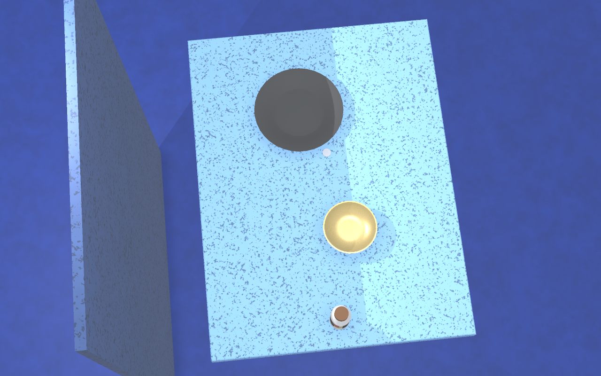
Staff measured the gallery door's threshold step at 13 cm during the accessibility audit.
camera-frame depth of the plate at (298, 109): 217 cm
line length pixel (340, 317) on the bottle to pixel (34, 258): 132 cm
